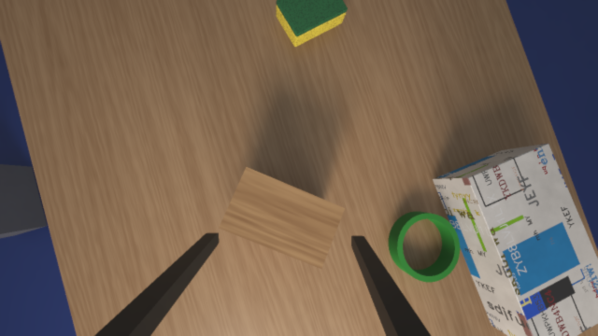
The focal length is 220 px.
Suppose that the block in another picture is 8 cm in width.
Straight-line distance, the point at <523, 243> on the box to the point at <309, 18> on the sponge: 40 cm.
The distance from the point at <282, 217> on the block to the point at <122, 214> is 22 cm.
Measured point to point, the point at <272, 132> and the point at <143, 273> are 25 cm apart.
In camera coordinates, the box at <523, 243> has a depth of 27 cm.
